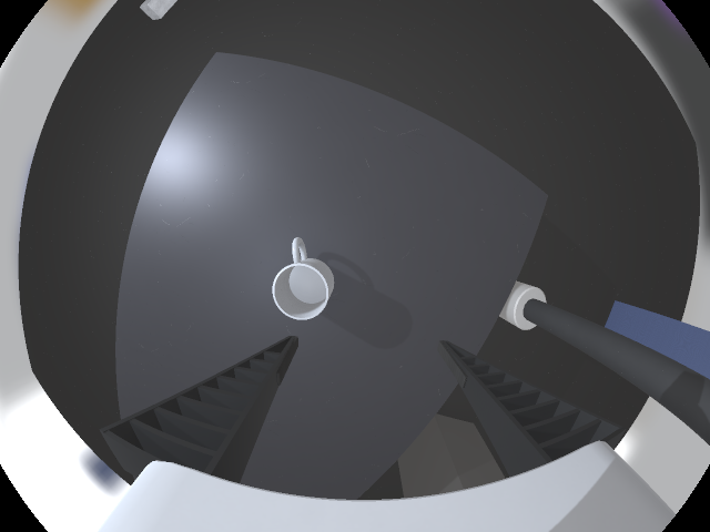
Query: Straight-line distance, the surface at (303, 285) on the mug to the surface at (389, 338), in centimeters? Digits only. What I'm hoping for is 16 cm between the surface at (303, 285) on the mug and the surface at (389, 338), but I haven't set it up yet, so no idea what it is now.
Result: 18
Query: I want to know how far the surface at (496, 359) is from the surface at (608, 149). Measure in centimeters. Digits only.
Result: 182
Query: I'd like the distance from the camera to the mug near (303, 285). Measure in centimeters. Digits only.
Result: 43
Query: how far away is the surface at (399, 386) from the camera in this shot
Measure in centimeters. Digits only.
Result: 45
